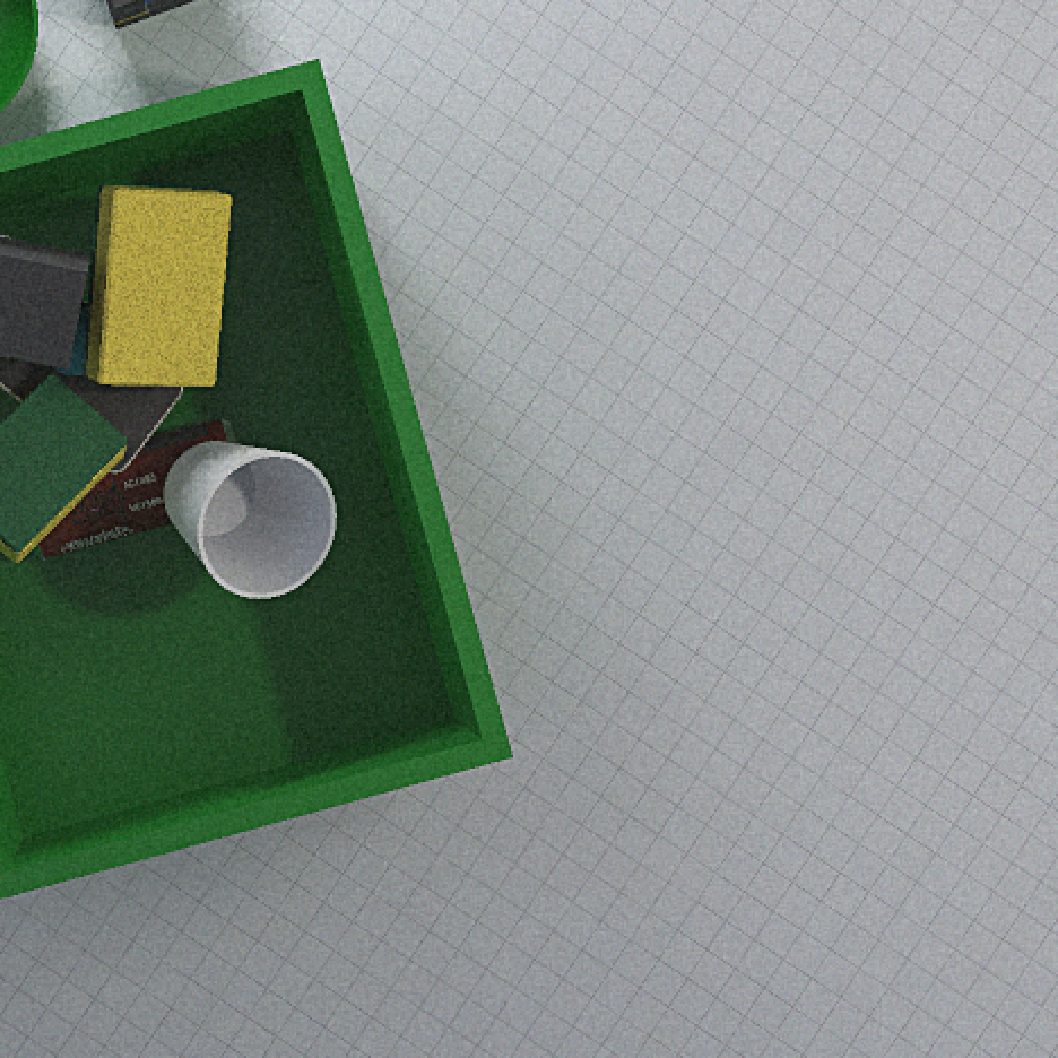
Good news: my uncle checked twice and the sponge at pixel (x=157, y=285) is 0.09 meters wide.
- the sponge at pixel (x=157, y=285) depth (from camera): 1.9 meters
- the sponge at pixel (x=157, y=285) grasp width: 0.09 meters
